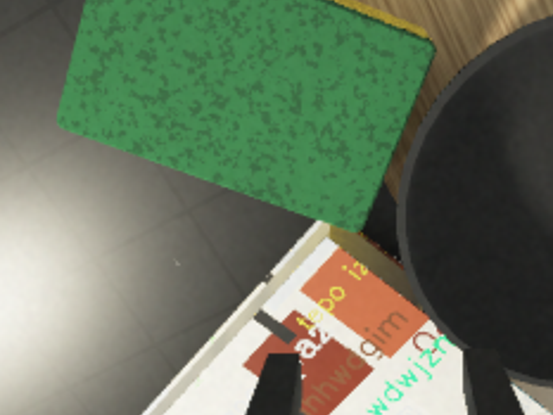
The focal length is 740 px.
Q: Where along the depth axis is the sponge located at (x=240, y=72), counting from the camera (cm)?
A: 23.9 centimeters
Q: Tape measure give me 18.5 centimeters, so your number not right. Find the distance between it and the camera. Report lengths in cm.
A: 18.5 centimeters
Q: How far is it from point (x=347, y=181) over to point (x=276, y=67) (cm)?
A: 3.5 centimeters
